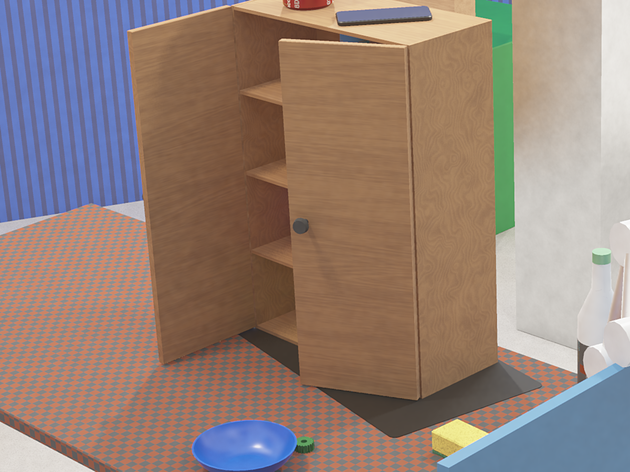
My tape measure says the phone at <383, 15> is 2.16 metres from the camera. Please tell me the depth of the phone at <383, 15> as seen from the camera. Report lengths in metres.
2.16 metres
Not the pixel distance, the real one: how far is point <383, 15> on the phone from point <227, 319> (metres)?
around 0.51 metres
